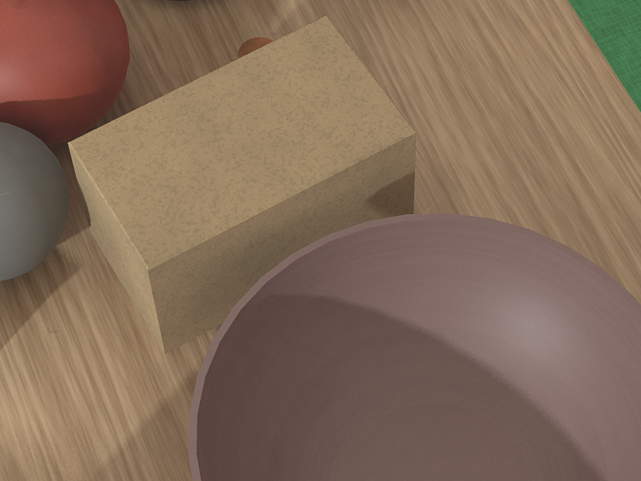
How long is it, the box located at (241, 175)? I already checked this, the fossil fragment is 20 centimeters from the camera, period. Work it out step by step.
Distance ≈ 75.1 cm
Edge pixels: (105, 255), (386, 94)
Span in pixels = √((386 - 105)² + (255 - 94)²) = 324 px
Focal length ≈ 1840 px
True span = distance · span in pixels / focal length = 75.1 · 324 / 1840 = 13.2 cm
